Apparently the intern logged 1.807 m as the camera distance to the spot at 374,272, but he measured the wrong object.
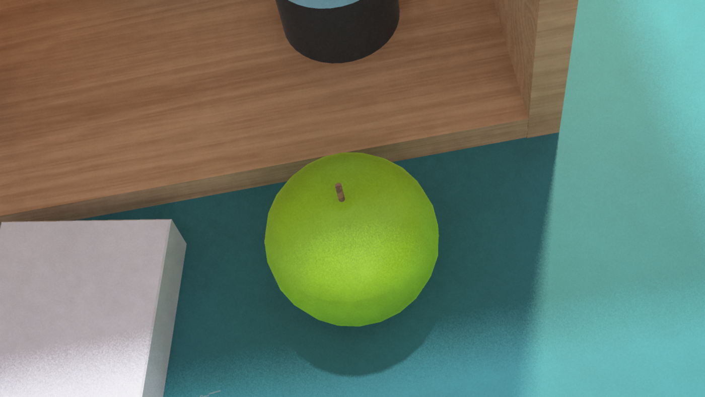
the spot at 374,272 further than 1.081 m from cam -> no
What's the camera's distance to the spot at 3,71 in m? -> roughly 0.466 m
